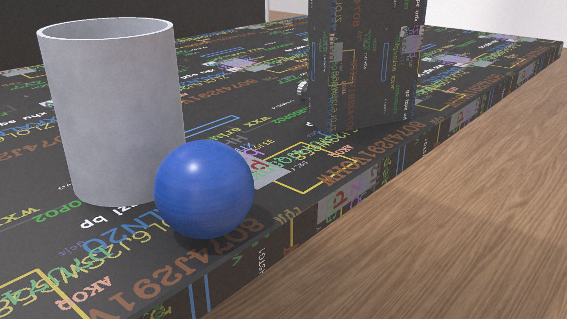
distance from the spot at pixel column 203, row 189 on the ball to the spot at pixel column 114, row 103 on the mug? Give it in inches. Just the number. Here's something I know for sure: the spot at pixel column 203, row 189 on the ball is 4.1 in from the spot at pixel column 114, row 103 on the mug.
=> 4.1
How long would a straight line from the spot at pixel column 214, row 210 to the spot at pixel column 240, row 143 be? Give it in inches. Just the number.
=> 7.8
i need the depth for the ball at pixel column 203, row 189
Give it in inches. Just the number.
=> 11.5
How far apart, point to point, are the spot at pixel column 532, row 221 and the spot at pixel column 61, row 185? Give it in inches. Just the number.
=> 80.4
